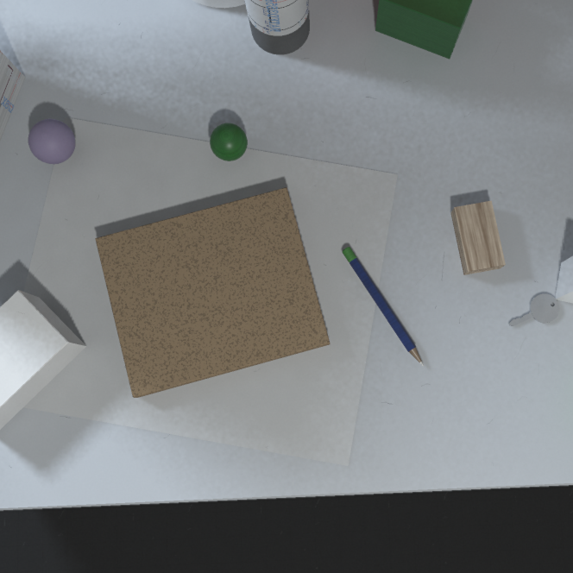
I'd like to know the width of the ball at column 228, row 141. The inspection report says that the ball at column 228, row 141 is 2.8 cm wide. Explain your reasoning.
True size ≈ 2.8 cm, as given
There's nothing to calculate: the width is 2.8 cm.
